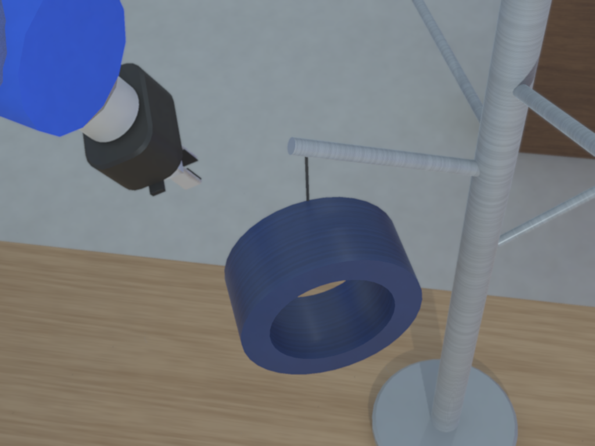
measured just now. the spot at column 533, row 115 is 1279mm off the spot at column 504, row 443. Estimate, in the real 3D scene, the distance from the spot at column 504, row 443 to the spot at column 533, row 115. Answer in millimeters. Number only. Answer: 1279
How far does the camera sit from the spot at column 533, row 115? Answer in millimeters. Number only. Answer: 1816
